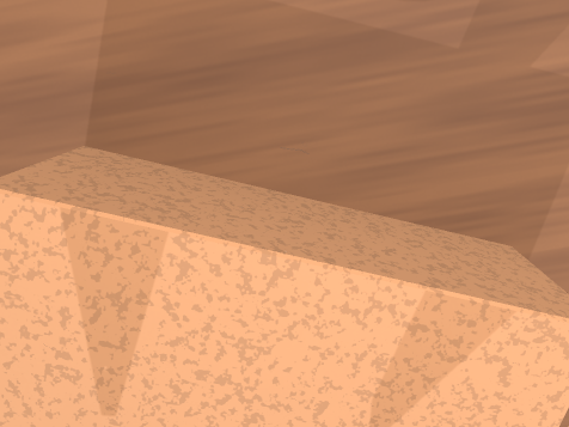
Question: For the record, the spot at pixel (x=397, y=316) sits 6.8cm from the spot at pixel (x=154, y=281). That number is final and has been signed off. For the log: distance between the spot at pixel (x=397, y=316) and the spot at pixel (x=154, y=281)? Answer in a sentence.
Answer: The direct distance between the spot at pixel (x=397, y=316) and the spot at pixel (x=154, y=281) works out to 6.8cm.

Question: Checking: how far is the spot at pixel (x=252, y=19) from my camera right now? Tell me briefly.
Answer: The spot at pixel (x=252, y=19) is at a depth of 17.7cm.

